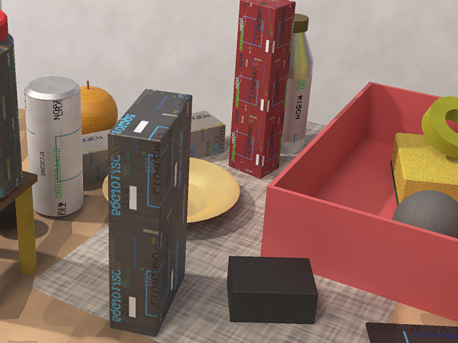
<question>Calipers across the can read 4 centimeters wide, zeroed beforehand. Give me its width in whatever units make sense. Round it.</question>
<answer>4 centimeters</answer>
